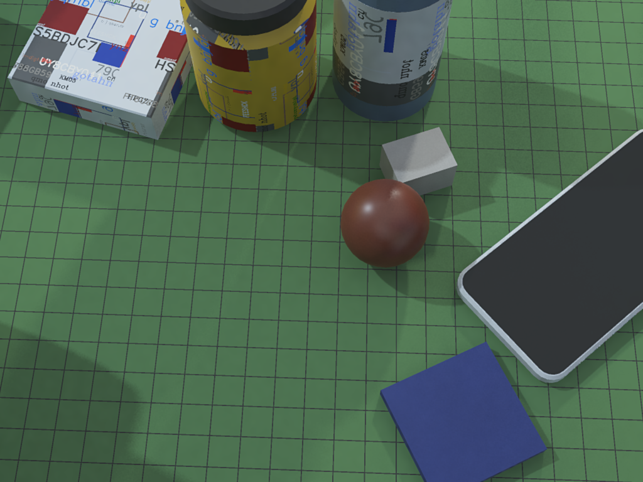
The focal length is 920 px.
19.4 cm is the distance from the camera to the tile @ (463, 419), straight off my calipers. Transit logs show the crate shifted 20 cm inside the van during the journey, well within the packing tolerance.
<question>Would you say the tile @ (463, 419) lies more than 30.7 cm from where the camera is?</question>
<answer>no</answer>
